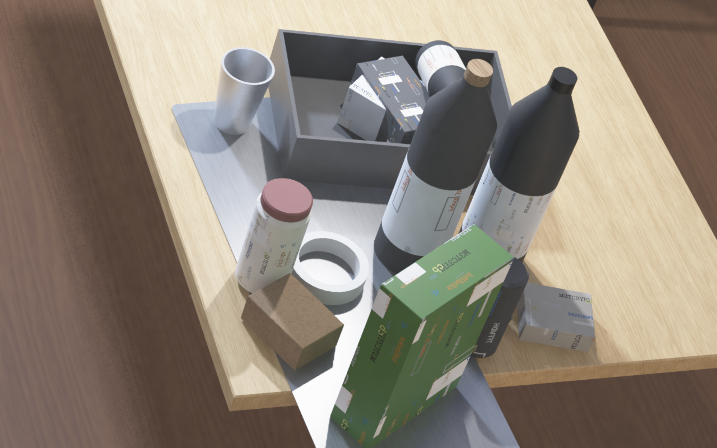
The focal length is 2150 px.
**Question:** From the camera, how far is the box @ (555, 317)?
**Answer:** 2.61 meters.

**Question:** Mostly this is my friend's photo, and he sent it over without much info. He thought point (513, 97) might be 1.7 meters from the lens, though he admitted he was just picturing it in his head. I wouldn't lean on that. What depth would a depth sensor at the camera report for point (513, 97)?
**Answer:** 2.93 meters.

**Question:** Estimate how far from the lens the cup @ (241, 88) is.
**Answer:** 2.66 meters.

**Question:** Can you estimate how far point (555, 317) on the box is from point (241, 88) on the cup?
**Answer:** 0.48 meters.

